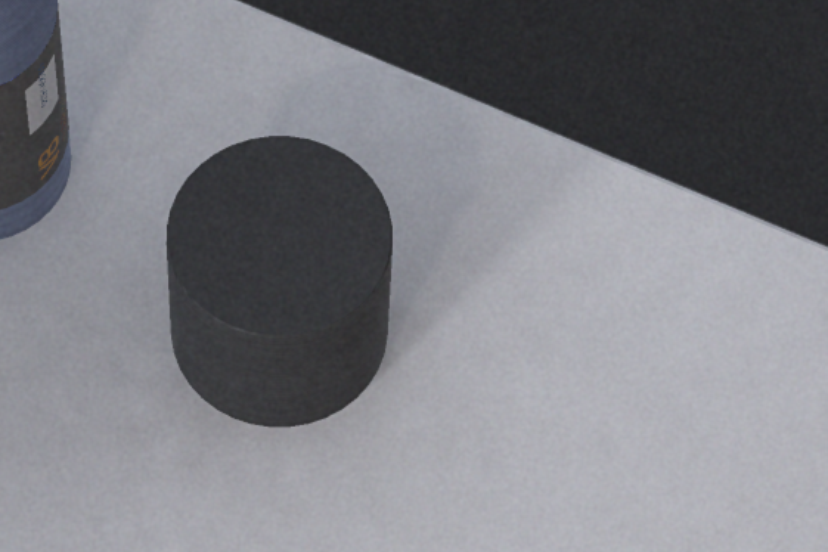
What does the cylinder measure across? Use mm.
49 mm, roughly.
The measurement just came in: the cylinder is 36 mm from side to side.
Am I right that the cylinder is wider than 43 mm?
No.
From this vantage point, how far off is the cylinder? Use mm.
697 mm.
